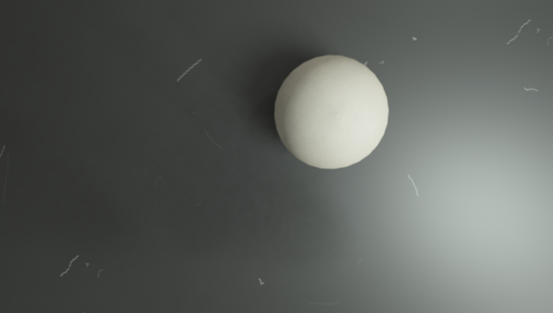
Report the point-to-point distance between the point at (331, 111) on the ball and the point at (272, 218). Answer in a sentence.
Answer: From the point at (331, 111) on the ball to the point at (272, 218) it is 2.7 inches.
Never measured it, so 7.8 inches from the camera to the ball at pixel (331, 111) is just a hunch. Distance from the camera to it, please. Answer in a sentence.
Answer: The range from the camera to the ball at pixel (331, 111) is 5.3 inches.
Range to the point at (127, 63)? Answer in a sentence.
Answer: The point at (127, 63) is at a depth of 6.8 inches.
